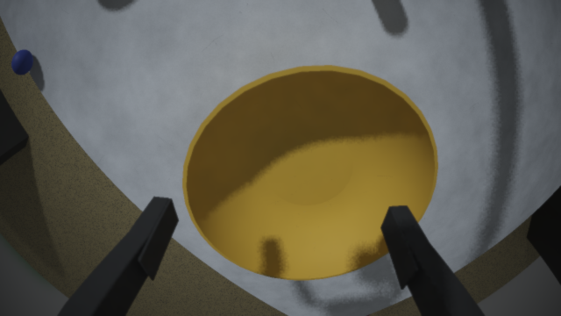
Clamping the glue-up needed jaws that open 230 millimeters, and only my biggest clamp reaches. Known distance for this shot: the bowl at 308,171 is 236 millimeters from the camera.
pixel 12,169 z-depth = 1332 millimeters.
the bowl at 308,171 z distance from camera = 236 millimeters.
